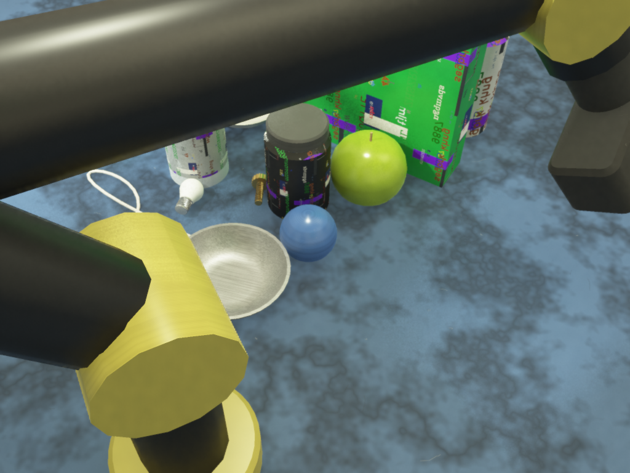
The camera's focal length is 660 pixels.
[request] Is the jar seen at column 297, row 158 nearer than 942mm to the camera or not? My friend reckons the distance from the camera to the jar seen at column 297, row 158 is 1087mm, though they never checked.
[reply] Yes
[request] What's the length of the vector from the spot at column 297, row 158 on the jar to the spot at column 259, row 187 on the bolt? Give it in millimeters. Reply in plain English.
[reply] Roughly 96mm.
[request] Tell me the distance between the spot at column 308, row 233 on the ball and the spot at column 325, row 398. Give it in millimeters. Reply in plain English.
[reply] Somewhere around 148mm.
